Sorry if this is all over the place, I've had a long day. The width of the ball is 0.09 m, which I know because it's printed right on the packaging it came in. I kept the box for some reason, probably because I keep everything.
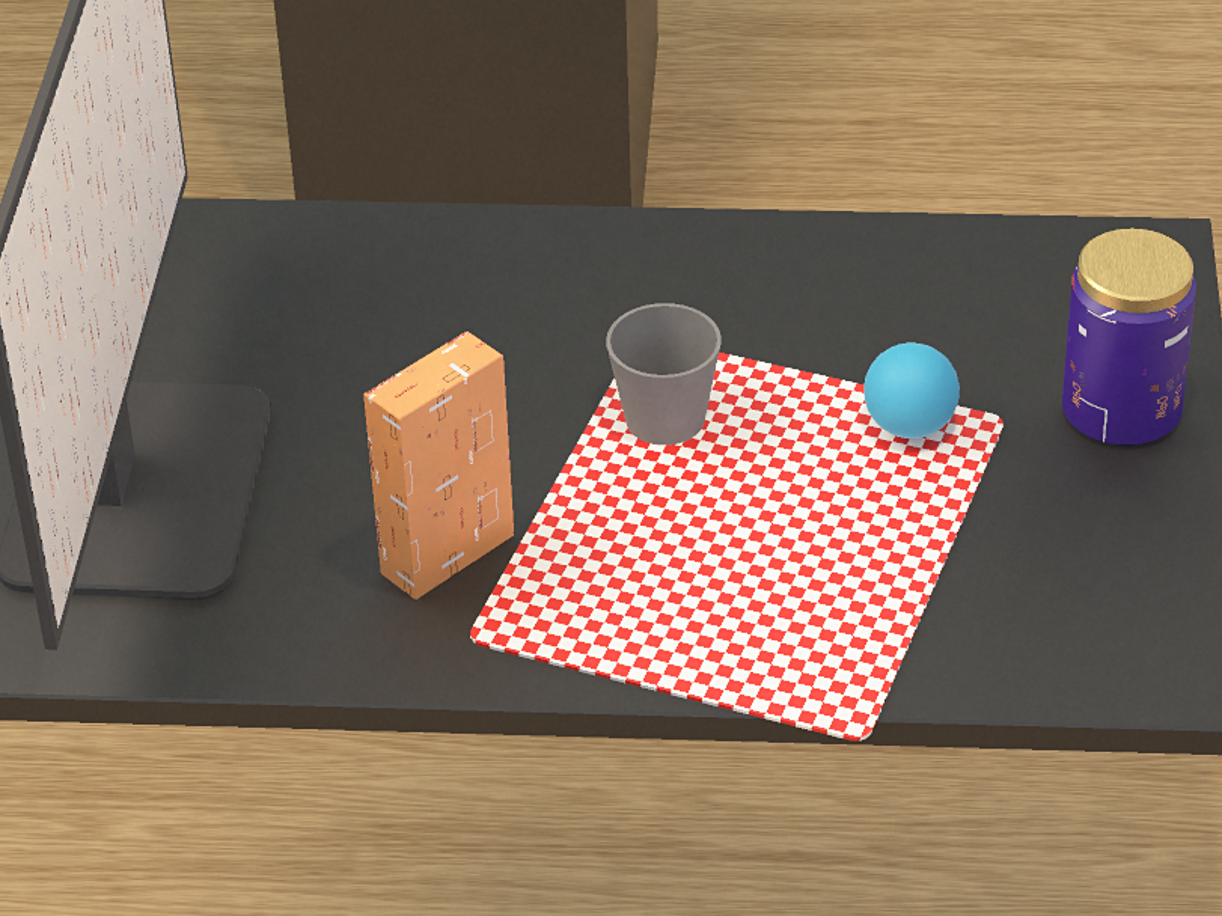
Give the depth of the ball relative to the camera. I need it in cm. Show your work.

True size = 9.0 cm (given)
Edges: (864, 390), (959, 390)
Apparent size = 959 - 864 = 95 px
Focal length ~ 3390 px
Distance = focal length * true size / apparent size = 3390 * 9.0 / 95 = 321.2 cm
